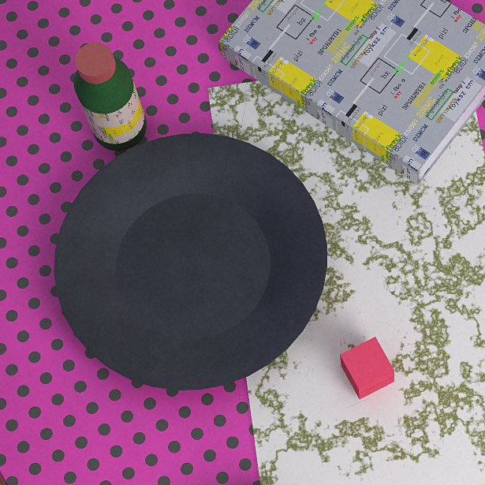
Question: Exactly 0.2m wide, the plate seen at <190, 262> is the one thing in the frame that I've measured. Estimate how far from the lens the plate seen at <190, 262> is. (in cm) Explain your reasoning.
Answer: Actual size ≈ 20.0 cm (as stated)
Edge pixels: (54, 261), (326, 261)
Apparent size = 326 - 54 = 272 px
Focal length ≈ 1560 px
Depth = focal length × actual size / apparent size = 1560 × 20.0 / 272 = 114.7 cm
